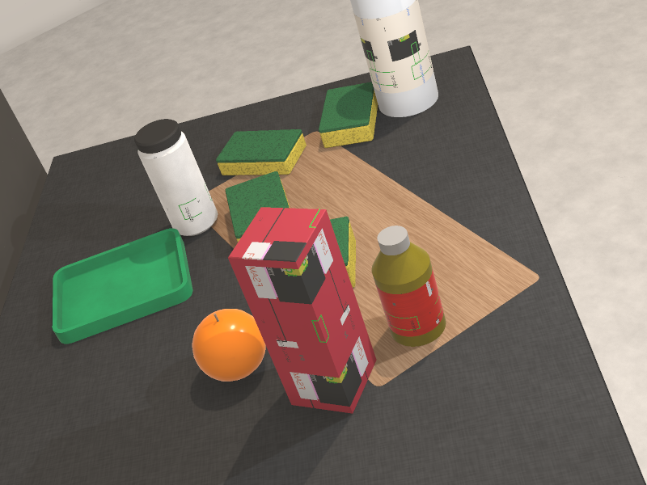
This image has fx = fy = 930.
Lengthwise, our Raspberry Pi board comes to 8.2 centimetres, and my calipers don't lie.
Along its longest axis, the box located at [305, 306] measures 21.5 centimetres.
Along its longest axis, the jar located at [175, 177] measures 15.5 centimetres.
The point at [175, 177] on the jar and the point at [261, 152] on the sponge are 16.5 centimetres apart.
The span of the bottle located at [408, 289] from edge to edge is 5.8 centimetres.
